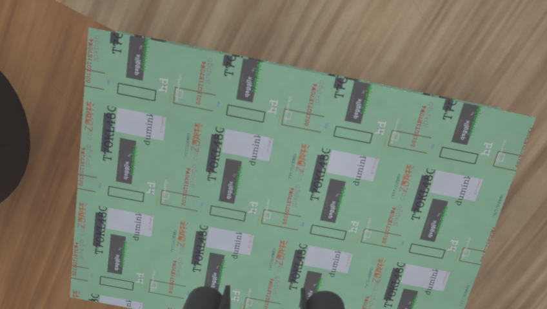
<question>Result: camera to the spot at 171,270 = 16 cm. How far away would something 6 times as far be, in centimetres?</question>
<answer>96 centimeters</answer>
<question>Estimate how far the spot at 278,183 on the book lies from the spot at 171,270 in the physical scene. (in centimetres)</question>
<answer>~5.8 centimeters</answer>
